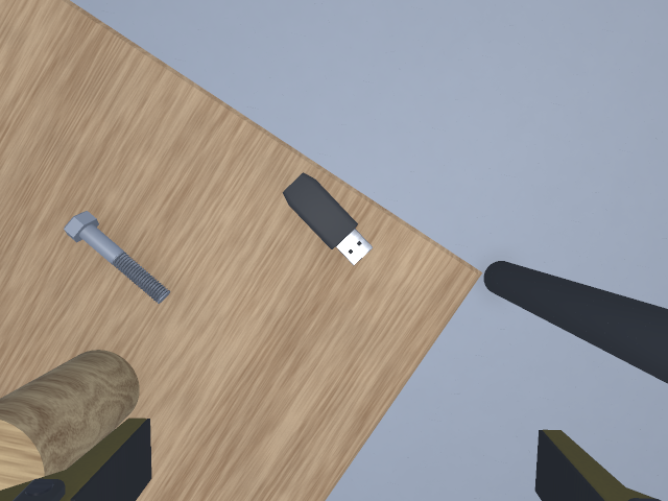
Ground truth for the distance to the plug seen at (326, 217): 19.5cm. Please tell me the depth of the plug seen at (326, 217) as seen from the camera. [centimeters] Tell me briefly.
The camera sees the plug seen at (326, 217) at a depth of 19.5cm.
